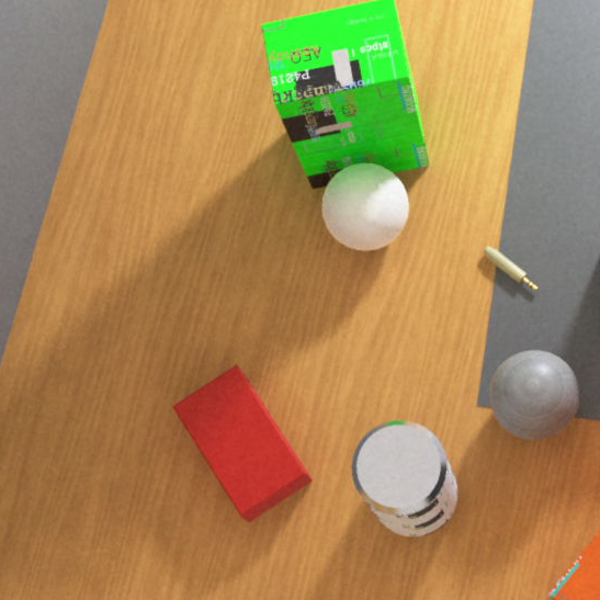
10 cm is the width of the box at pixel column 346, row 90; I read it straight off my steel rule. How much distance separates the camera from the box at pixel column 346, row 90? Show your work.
True span = 10.0 cm (from the question)
Opposite edges: (277, 109), (412, 80)
Span in pixels = √((412 − 277)² + (109 − 80)²) = 138 px
Focal length ≈ 1640 px
Depth = focal length × true span ÷ span in pixels = 1640 × 10.0 ÷ 138 = 118.8 cm
